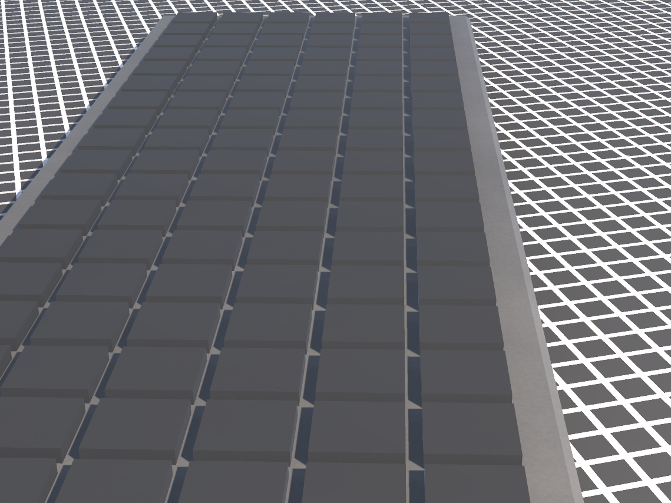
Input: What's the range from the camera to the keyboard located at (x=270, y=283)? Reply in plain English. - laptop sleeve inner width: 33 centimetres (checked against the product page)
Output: 25.4 centimetres or so.
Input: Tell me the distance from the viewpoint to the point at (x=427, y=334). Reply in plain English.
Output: About 23.1 centimetres.
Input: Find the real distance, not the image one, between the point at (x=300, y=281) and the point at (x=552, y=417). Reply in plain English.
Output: ~6.8 centimetres
